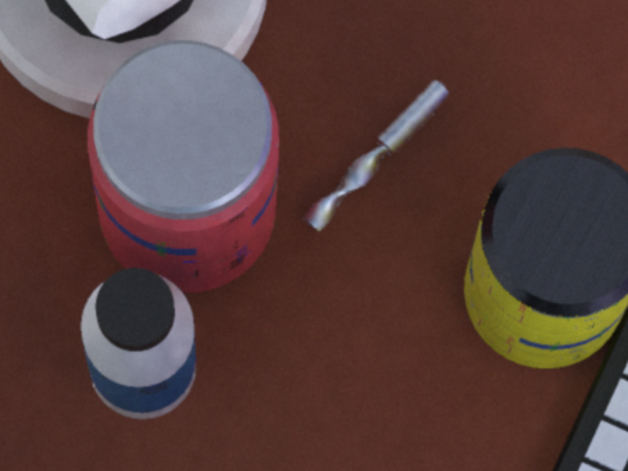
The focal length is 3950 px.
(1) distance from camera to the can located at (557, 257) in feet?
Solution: It's roughly 4.9 feet from the lens.
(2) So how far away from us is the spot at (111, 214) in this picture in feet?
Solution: I'd estimate 5 feet.
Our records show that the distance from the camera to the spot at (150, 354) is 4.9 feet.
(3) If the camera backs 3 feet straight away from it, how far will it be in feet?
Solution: That would be 7.9 feet.
